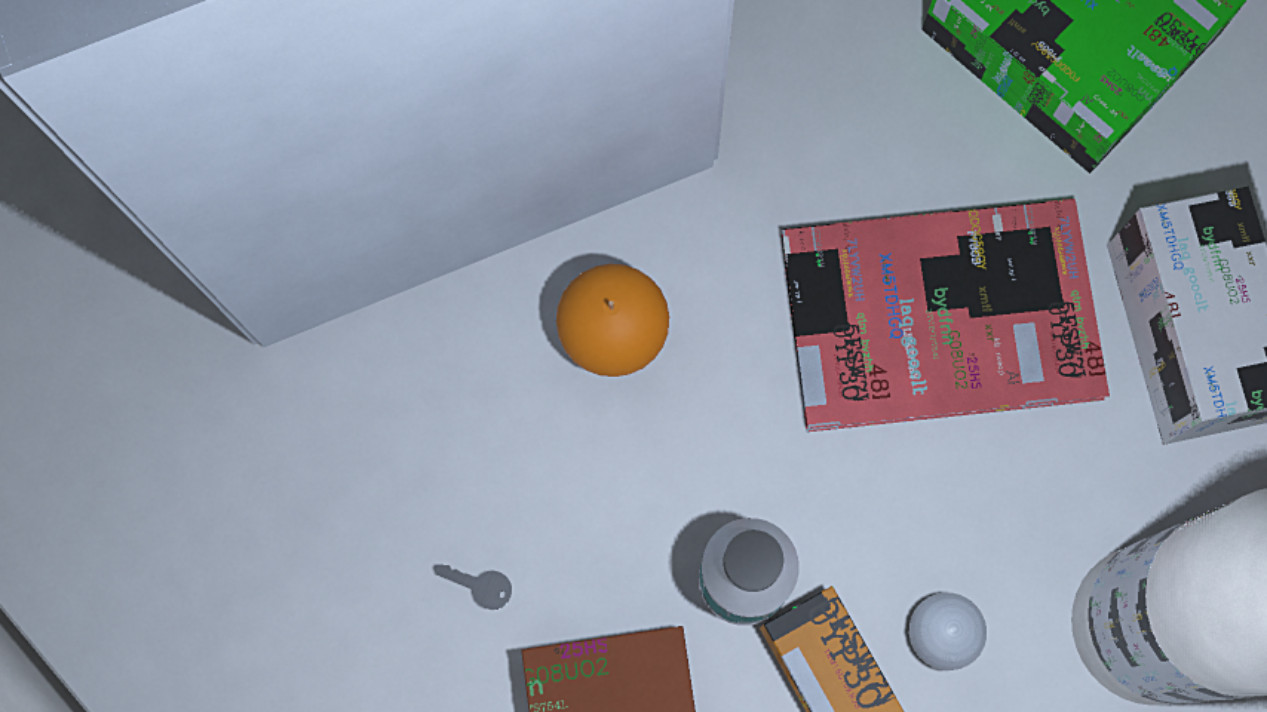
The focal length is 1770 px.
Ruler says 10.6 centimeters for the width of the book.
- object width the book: 10.6 centimeters.
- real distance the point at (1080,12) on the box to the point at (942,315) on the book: 17 centimeters.
